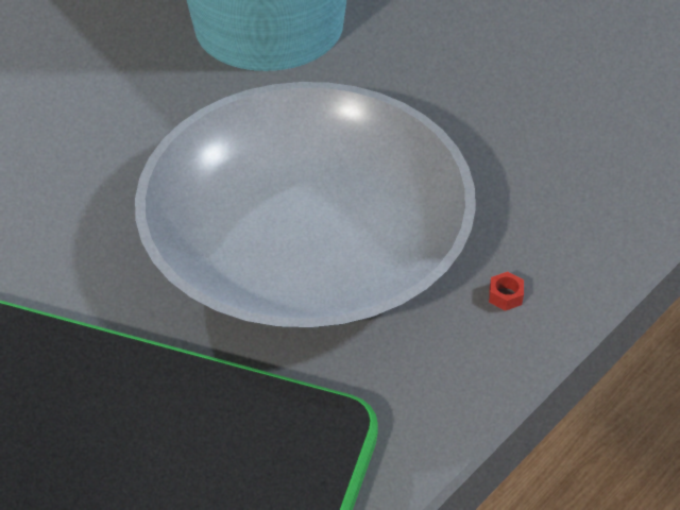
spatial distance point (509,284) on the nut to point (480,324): 16 mm
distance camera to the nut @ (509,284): 336 mm
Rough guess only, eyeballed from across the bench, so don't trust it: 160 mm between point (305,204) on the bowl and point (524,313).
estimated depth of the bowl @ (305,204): 355 mm
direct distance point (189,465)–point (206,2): 169 mm
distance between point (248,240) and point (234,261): 9 mm
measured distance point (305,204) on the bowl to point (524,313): 76 mm
